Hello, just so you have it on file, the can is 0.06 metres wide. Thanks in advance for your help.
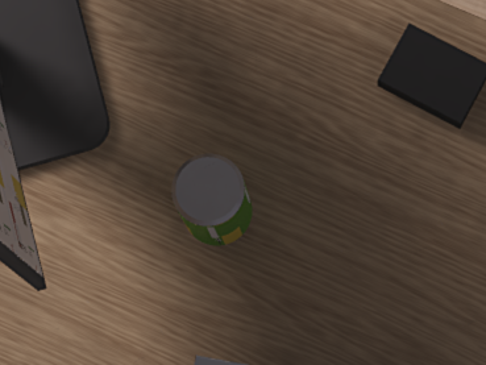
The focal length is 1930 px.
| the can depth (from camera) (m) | 1.63 |
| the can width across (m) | 0.06 |
